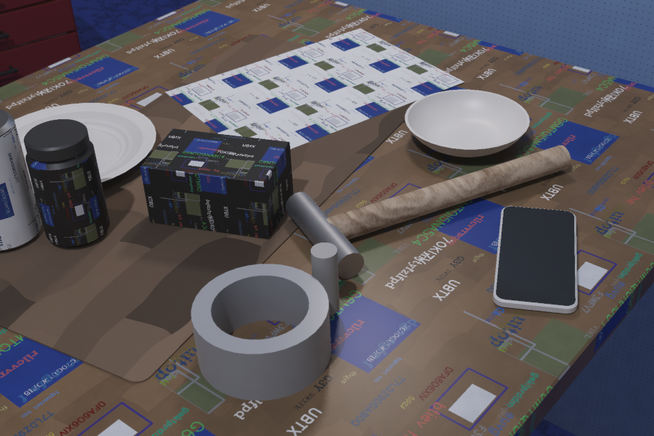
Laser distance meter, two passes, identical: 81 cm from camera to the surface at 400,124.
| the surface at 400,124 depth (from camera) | 81 cm |
